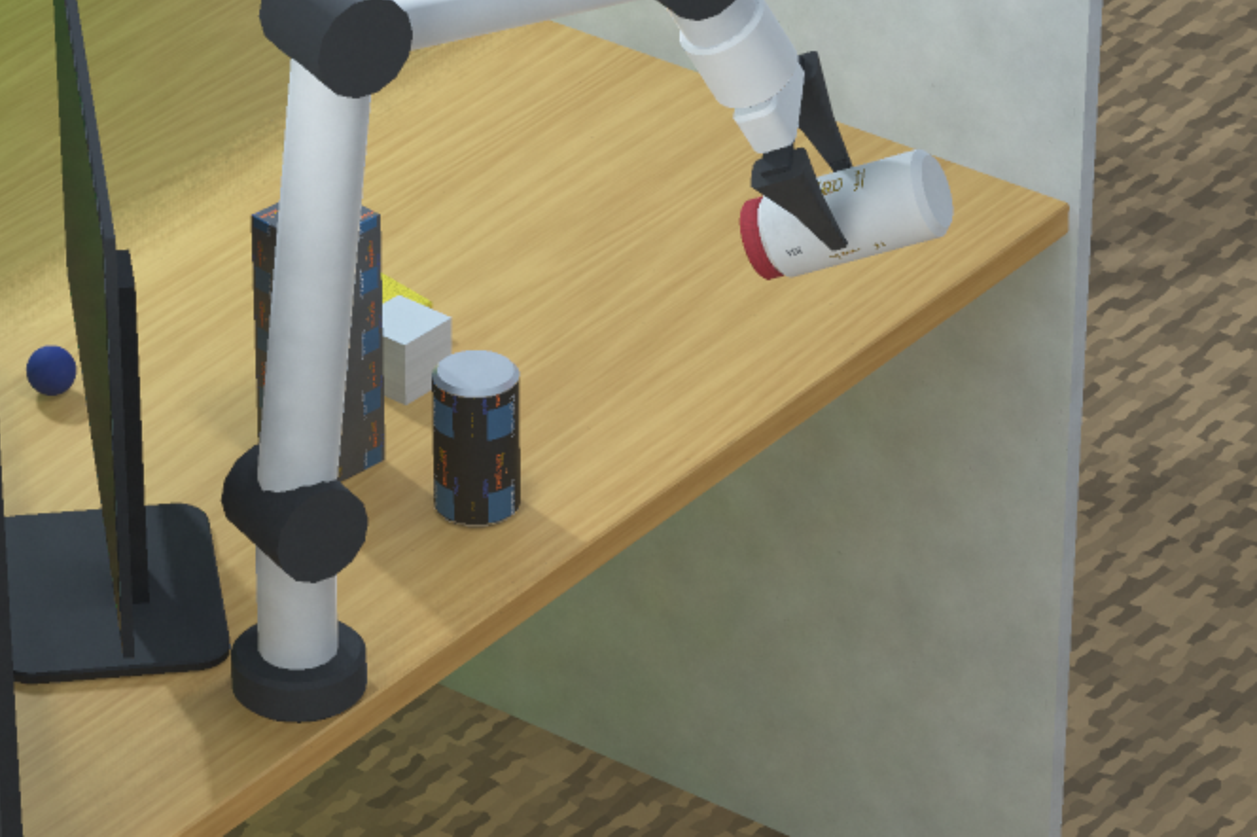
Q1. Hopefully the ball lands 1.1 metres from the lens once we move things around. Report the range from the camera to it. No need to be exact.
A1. 4.6 metres

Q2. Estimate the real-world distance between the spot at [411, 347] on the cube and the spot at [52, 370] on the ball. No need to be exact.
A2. 0.3 metres

